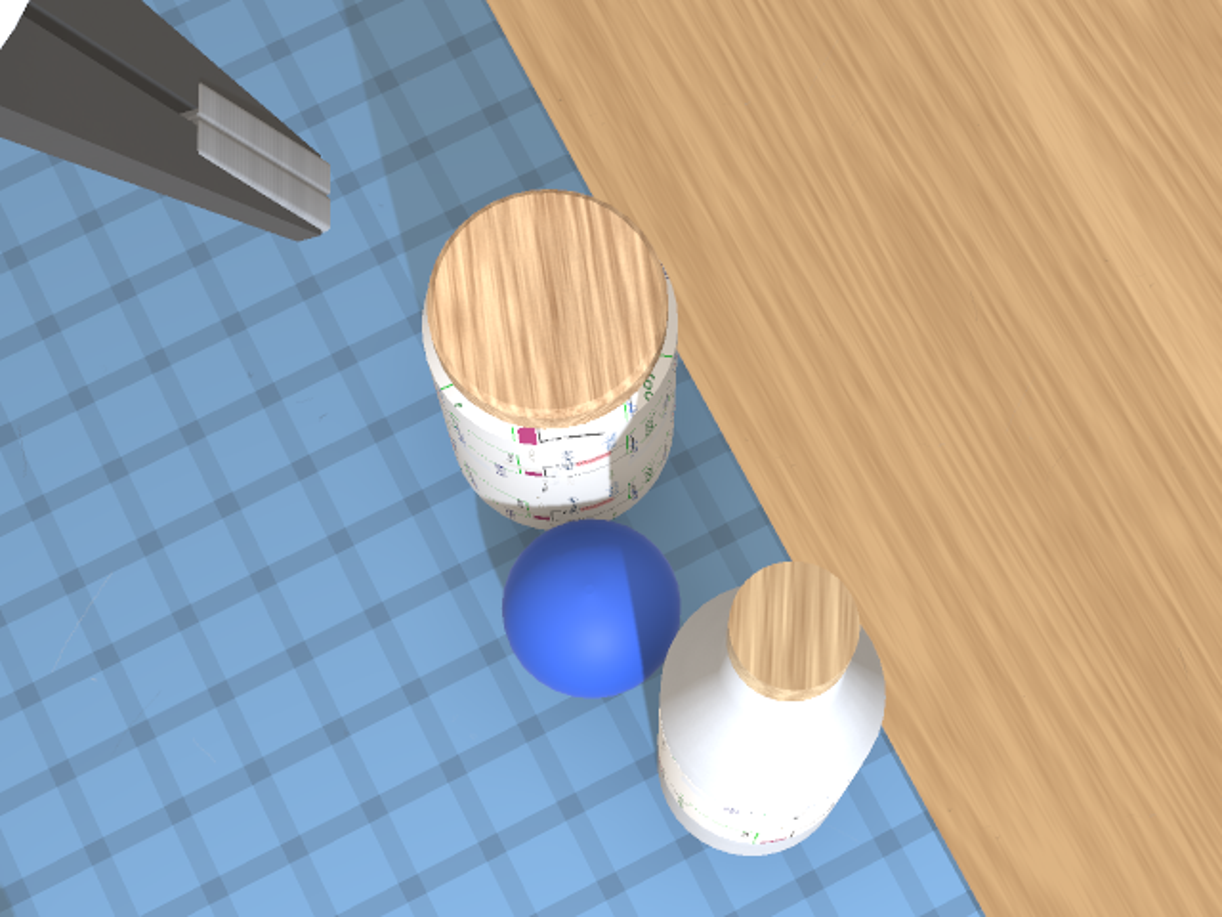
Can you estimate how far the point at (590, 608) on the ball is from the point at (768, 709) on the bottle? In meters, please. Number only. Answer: 0.159
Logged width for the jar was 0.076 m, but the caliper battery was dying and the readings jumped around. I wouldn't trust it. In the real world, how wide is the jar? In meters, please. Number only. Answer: 0.071
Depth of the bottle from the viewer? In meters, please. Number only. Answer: 0.567
